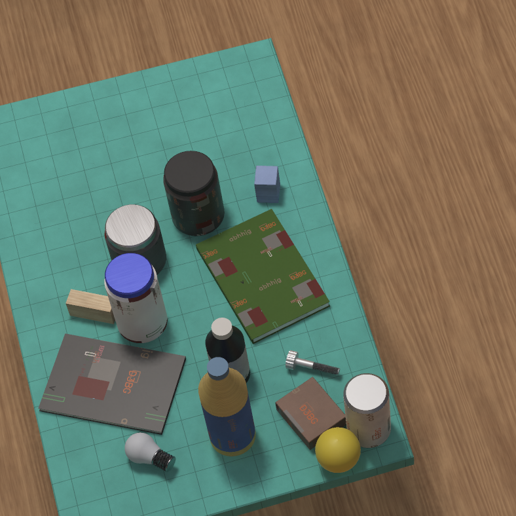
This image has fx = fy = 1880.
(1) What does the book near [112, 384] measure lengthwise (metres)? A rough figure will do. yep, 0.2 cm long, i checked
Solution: I think there's been a mix-up: it looks like 0.2m, not 0.2 cm.
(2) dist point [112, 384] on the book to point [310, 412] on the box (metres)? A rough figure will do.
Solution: 0.3m
